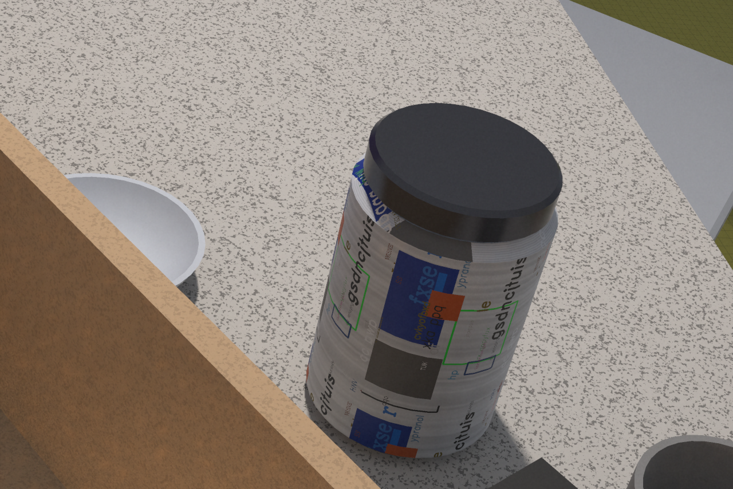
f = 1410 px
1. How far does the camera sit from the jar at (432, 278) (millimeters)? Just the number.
522
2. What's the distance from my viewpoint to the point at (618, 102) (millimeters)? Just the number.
867
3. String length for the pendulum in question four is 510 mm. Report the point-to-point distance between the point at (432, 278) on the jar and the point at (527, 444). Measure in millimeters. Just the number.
119
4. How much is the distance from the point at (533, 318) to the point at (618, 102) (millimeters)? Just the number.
238
